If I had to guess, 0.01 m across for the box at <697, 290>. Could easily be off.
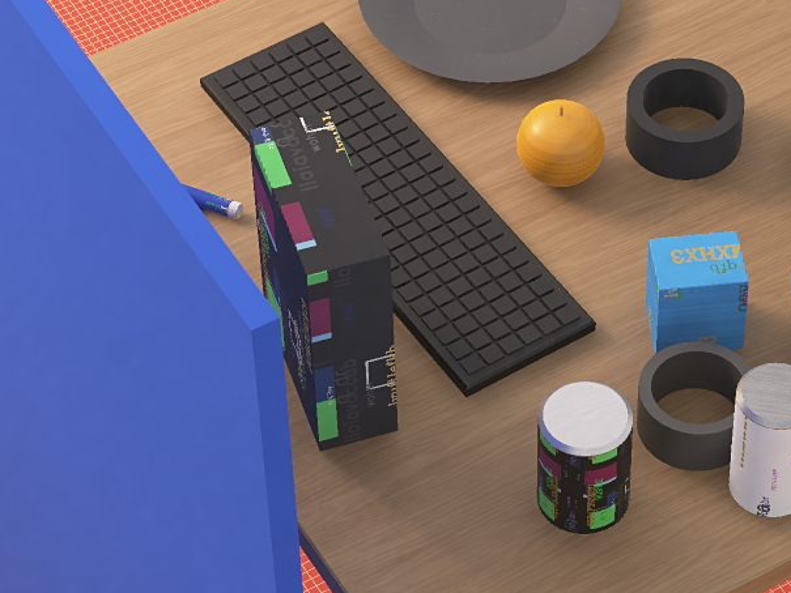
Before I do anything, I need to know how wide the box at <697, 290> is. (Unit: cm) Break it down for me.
Distance from the camera ≈ 260.4 cm
Edges: (647, 294), (747, 289)
Size in the image = √((747 - 647)² + (294 - 289)²) = 100 px
Focal length ≈ 3190 px
Physical size = distance from the camera × size in the image / focal length = 260.4 × 100 / 3190 = 8.2 cm
